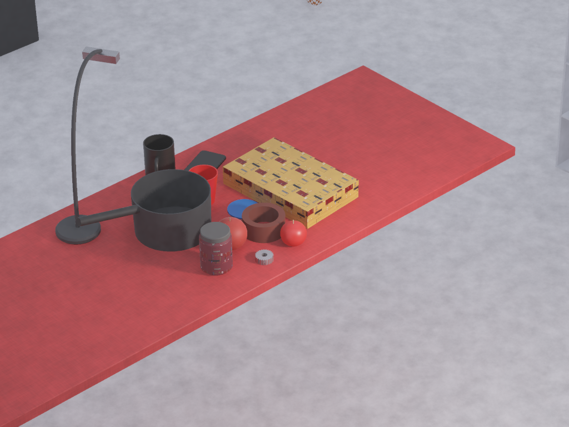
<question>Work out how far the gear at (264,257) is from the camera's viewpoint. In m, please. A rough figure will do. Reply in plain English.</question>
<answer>The scene depth at the gear at (264,257) is 4.5 m.</answer>
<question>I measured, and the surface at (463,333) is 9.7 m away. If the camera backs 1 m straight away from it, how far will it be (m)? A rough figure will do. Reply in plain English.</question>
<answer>That comes to 10.7 m.</answer>
